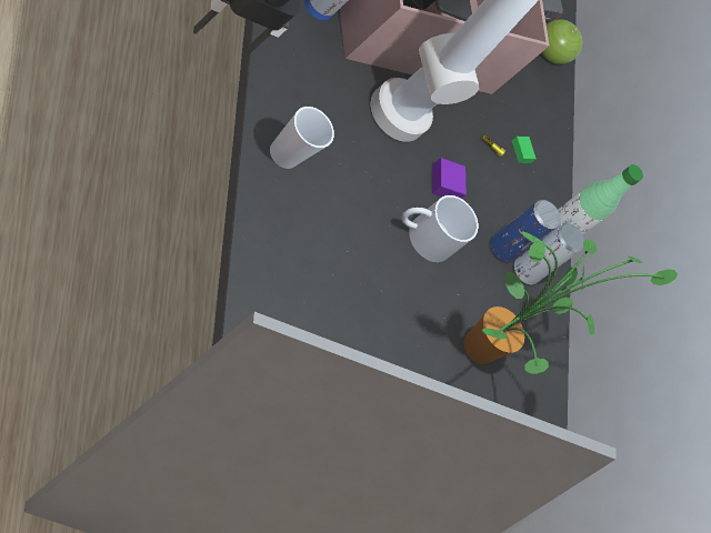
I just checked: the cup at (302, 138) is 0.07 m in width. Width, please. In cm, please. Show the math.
True size = 7.0 cm (given)
There's nothing to calculate: the width is 7.0 cm.
